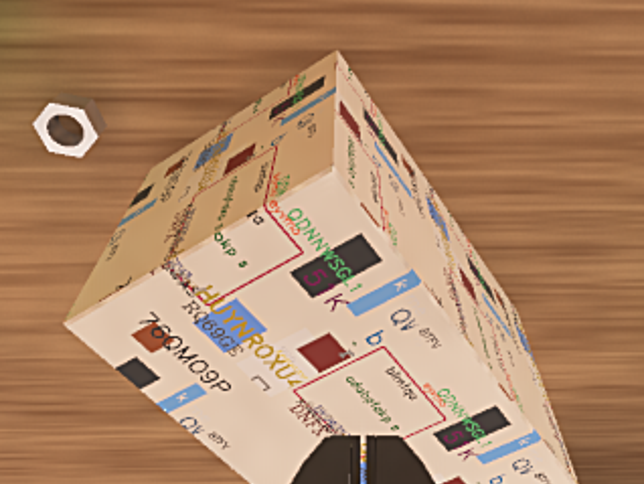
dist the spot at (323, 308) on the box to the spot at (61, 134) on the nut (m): 0.11
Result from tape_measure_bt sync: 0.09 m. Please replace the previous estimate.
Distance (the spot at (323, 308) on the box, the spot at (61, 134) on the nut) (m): 0.09
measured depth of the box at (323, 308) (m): 0.12
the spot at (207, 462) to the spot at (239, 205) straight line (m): 0.16
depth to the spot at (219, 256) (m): 0.11
